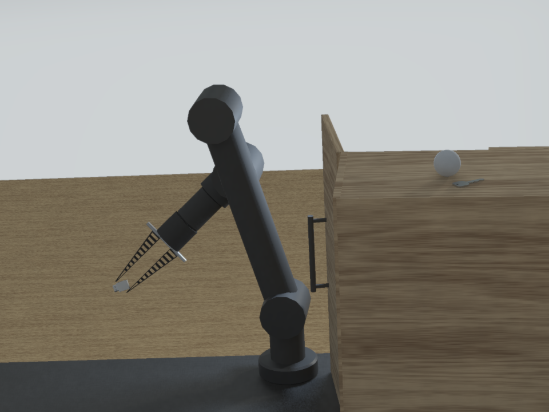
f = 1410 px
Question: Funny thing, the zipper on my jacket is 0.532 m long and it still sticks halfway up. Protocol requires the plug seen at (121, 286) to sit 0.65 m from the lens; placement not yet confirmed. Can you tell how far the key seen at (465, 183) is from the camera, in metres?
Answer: The key seen at (465, 183) sits about 2.2 m away.

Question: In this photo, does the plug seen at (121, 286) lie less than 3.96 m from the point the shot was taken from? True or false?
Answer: true

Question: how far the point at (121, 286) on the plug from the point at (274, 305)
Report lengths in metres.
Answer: It's about 0.31 m.

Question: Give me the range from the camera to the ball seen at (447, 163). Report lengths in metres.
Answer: Estimated at 2.22 m.

